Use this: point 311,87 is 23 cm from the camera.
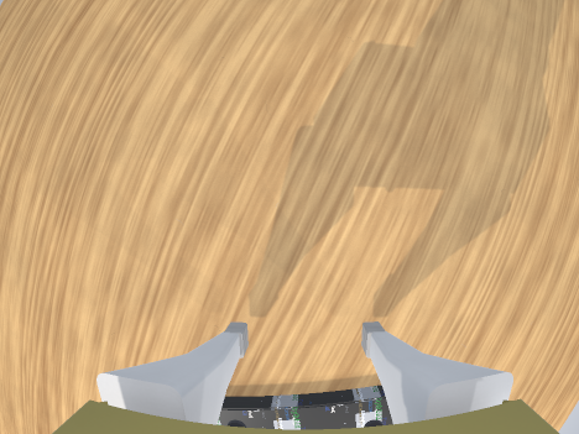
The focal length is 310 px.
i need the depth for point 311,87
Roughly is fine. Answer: 23 cm
